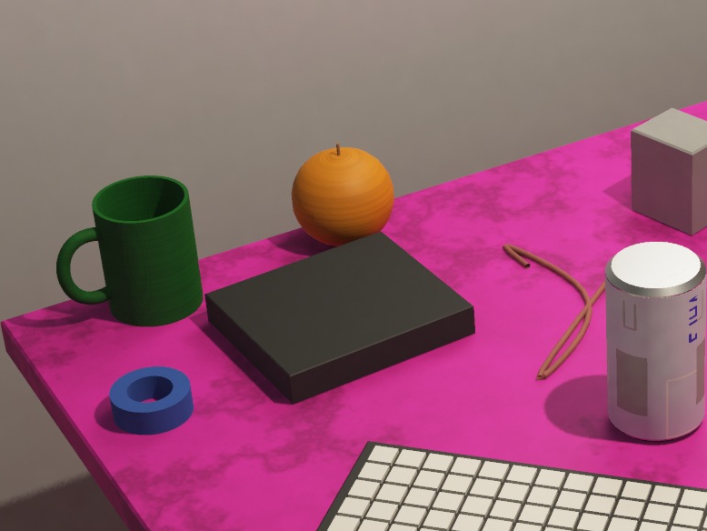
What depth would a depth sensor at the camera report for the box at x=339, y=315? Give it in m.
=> 1.51 m
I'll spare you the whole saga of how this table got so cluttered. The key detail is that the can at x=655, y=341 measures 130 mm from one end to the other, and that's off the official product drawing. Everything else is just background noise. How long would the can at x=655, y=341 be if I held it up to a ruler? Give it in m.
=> 0.13 m
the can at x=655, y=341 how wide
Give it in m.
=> 0.06 m
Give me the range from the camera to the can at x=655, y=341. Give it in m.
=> 1.32 m
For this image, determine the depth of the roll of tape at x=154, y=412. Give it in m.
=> 1.39 m
